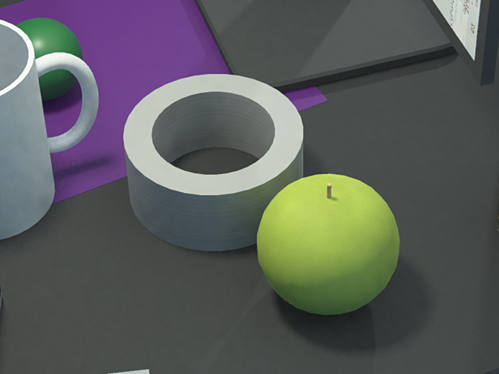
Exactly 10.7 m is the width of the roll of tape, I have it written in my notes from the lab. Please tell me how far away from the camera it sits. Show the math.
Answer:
10.7 m can't be right, so I'll go by the picture.
Physical span ~ 10.7 cm
Endpoints: (126, 162), (302, 162)
Apparent span = 302 - 126 = 176 px
Focal length ~ 1510 px
Depth = focal length * physical span / apparent span = 1510 * 10.7 / 176 = 91.8 cm
